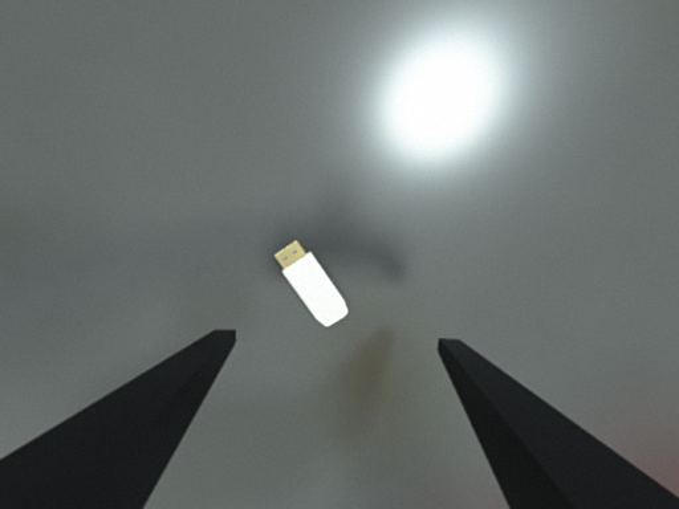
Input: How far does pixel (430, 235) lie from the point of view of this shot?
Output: roughly 15.6cm
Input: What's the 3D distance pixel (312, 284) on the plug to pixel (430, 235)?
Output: roughly 6.8cm
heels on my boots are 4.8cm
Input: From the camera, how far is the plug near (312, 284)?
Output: roughly 15.2cm
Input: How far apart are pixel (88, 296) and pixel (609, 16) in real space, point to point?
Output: roughly 30.1cm
